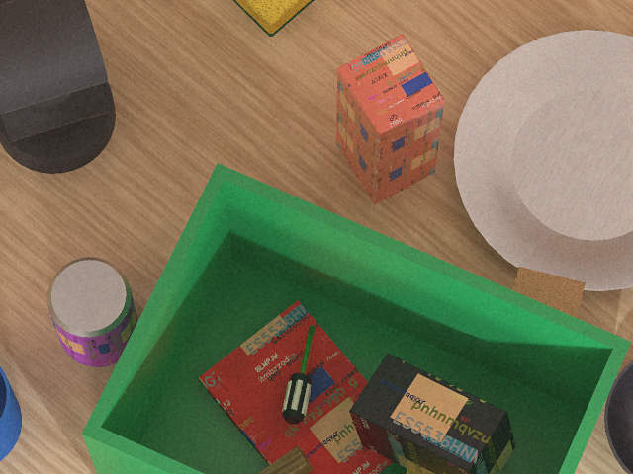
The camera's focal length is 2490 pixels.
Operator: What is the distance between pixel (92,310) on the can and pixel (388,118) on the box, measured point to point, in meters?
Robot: 0.31
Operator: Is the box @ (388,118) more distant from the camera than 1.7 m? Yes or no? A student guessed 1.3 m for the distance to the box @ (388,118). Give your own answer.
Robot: yes
